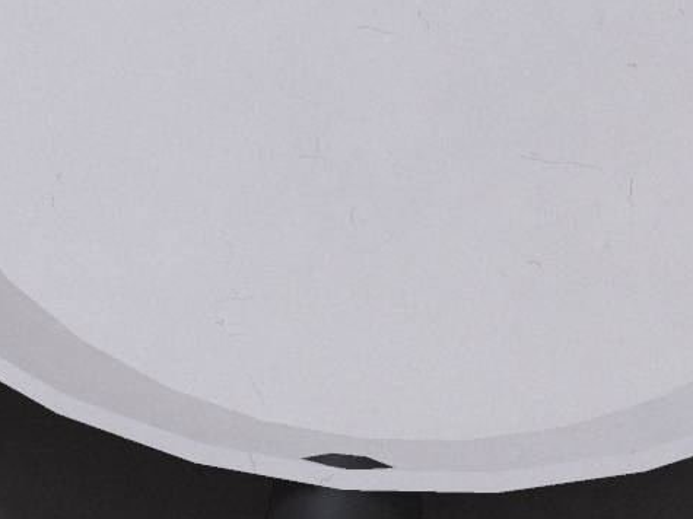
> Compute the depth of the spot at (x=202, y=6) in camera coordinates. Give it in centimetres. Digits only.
44
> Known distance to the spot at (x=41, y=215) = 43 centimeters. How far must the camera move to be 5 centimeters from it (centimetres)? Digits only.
38
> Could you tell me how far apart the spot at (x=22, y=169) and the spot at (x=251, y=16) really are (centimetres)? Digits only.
5
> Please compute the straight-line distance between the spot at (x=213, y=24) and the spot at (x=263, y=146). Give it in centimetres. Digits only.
3
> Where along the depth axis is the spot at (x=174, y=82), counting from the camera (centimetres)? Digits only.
44
